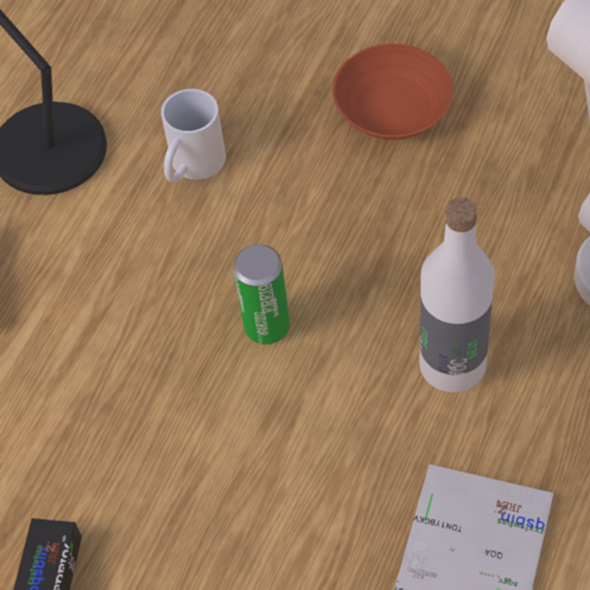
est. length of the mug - 0.4 feet
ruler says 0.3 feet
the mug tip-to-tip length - 0.3 feet
